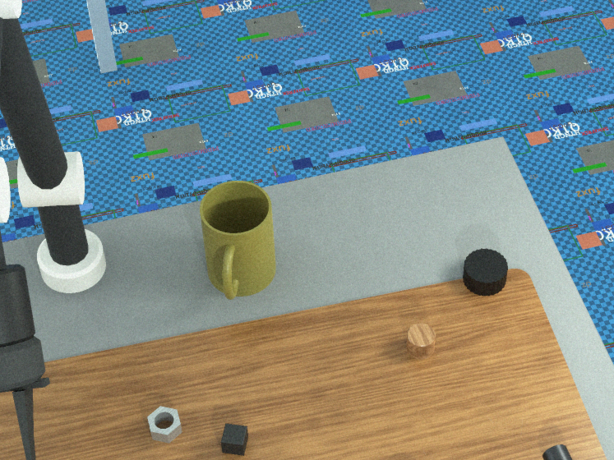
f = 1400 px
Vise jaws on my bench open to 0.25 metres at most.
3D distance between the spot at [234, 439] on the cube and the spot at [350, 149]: 1.6 metres
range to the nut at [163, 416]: 1.5 metres
